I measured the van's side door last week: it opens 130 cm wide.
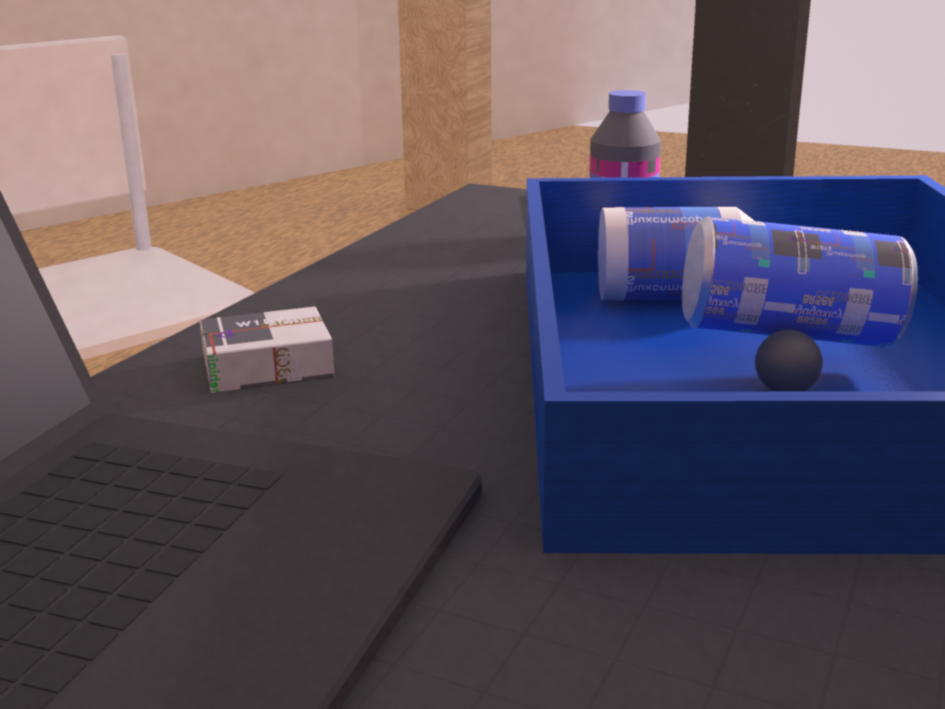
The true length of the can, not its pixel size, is 13 cm.
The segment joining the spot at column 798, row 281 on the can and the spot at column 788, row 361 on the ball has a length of 5 cm.
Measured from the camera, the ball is 61 cm away.
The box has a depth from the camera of 65 cm.
